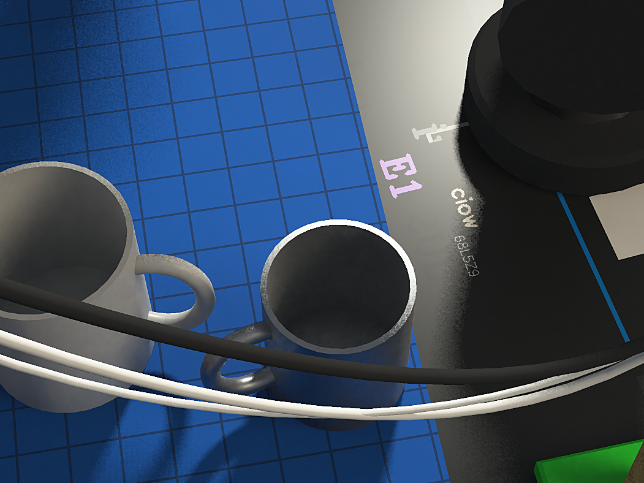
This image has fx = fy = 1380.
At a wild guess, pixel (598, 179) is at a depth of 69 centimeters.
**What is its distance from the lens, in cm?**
78.1 centimeters

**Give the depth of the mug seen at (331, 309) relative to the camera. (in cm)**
75.3 centimeters

